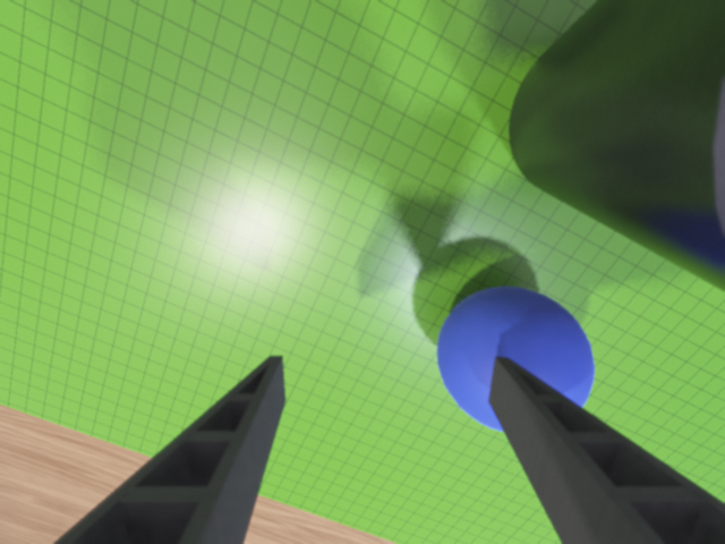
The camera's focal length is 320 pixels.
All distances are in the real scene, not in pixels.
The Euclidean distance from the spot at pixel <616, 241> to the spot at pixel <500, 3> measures 11 cm.
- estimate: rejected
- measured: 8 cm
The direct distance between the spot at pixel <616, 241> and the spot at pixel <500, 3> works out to 8 cm.
